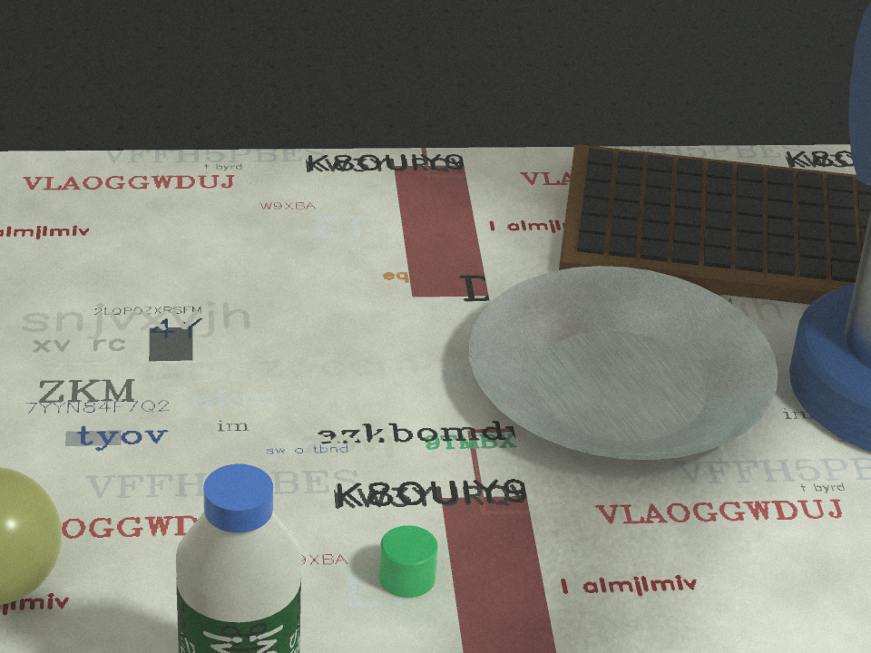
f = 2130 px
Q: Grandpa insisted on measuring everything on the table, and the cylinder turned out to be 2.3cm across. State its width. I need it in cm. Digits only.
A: 2.3
